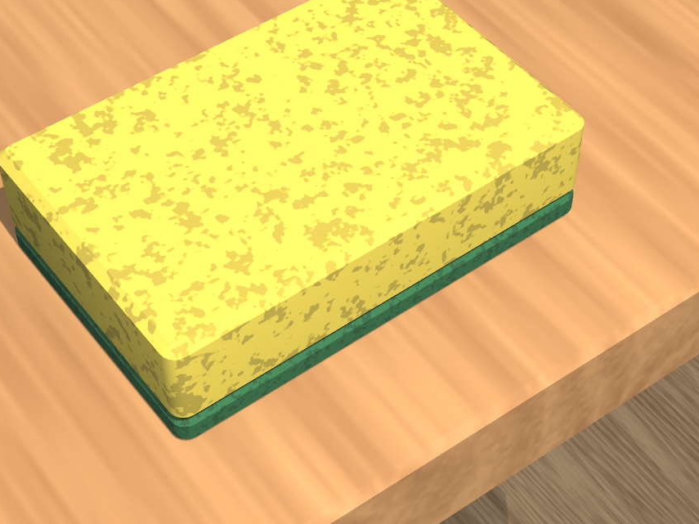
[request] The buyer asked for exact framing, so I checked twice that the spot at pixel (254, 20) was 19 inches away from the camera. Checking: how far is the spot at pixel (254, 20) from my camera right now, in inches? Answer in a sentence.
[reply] It's 19 inches.
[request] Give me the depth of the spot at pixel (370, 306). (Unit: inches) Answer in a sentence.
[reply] The depth is 15 inches.
